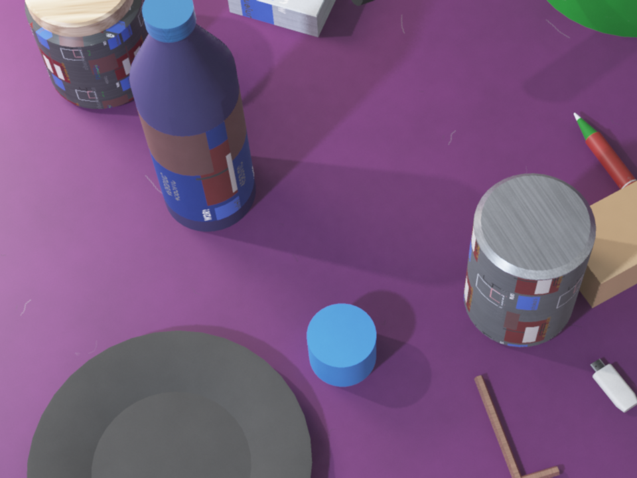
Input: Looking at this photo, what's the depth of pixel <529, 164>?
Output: 920 mm
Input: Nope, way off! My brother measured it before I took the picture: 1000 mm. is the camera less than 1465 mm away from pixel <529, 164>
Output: Yep
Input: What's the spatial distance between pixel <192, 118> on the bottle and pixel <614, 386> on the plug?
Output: 352 mm
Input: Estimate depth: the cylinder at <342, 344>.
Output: 894 mm
